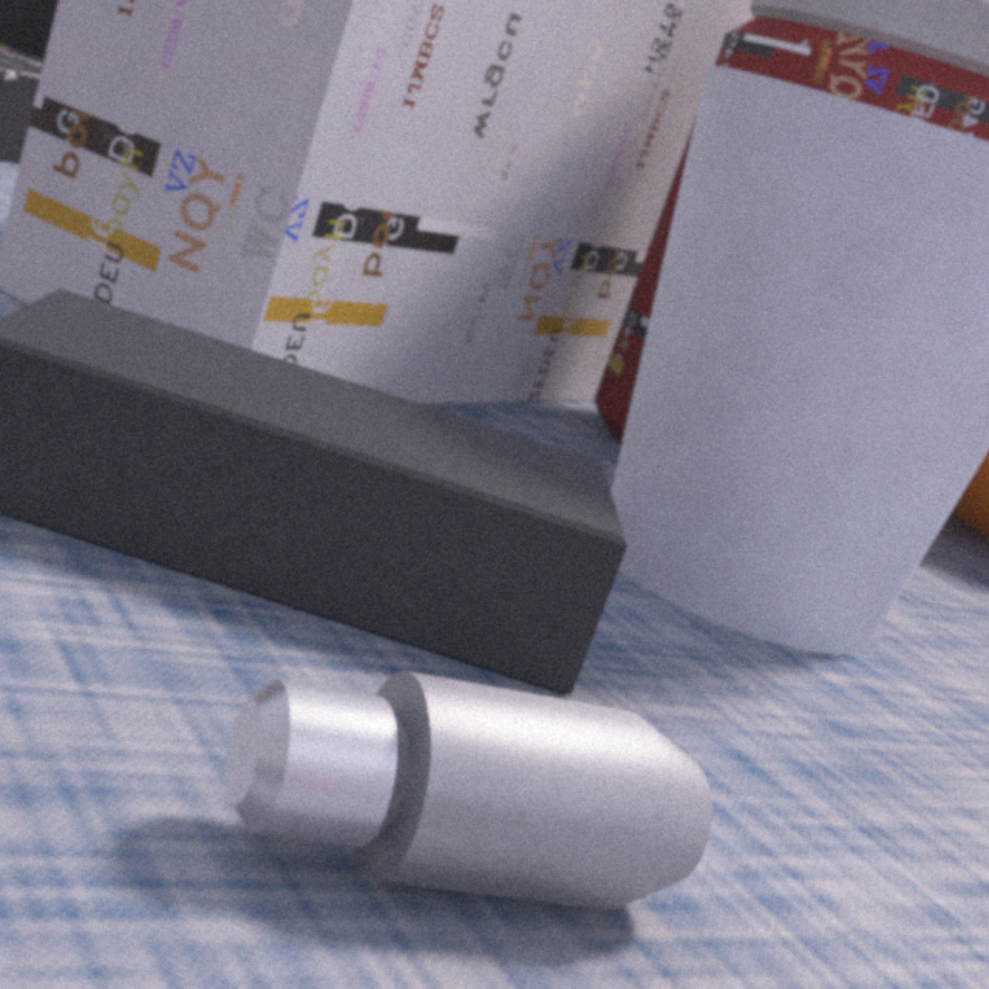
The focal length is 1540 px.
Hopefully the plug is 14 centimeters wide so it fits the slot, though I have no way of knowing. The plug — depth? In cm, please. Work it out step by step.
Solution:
Actual span ≈ 1.8 cm
Edge pixels: (452, 889), (486, 687)
Span in pixels = √((486 - 452)² + (889 - 687)²) = 205 px
Depth = focal length · actual span / span in pixels = 1540 · 1.8 / 205 = 13.5 cm
